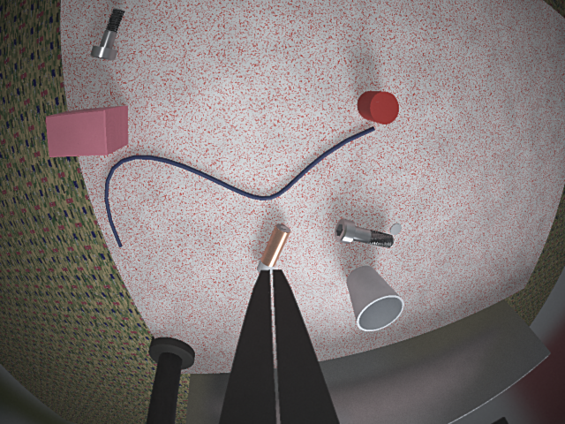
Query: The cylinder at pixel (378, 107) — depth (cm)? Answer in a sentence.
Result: The depth of the cylinder at pixel (378, 107) is 25 centimeters.
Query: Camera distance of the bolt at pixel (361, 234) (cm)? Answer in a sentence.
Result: The depth of the bolt at pixel (361, 234) is 33 centimeters.
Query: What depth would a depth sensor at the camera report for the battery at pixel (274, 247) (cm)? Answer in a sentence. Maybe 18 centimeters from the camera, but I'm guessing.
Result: Measured from the camera, the battery at pixel (274, 247) is 32 centimeters away.
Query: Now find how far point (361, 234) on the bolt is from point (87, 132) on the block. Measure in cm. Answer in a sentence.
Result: The 3D distance between point (87, 132) on the block and point (361, 234) on the bolt comes to 34 centimeters.
